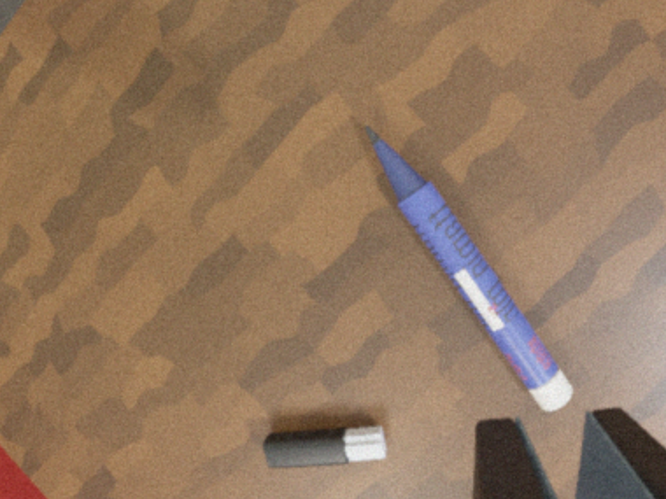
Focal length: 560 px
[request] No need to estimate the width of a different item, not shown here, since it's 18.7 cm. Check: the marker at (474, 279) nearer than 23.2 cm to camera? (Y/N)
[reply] Y.
